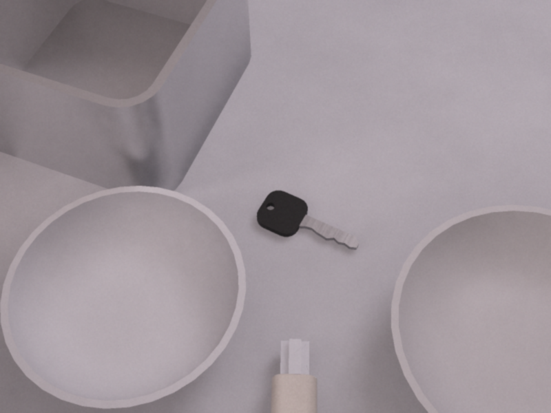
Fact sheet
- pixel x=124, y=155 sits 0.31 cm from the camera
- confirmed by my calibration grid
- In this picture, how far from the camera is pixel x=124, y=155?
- Roughly 0.311 m. The 0.31 cm figure must have the wrong number or unit.
